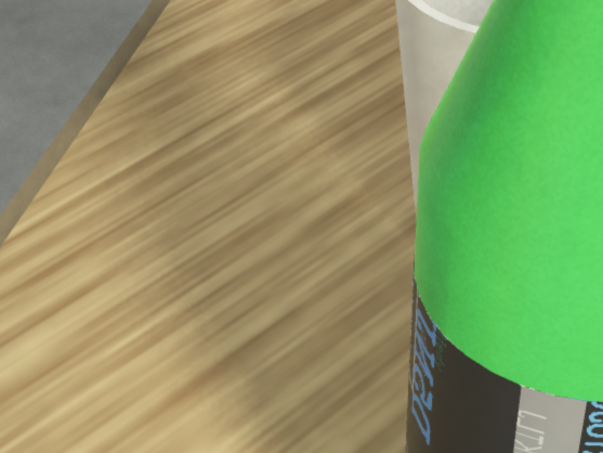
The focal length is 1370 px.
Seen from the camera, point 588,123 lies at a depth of 18.8 cm.
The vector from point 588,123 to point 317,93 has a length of 28.8 cm.
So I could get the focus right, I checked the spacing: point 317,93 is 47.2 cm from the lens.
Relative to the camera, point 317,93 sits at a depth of 47.2 cm.
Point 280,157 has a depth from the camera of 44.5 cm.
